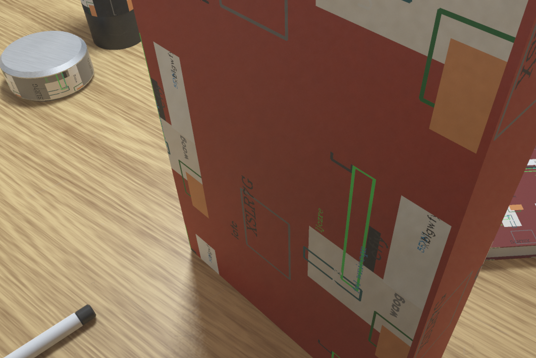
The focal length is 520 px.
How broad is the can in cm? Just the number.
8.2

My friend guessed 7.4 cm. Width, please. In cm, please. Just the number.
8.2

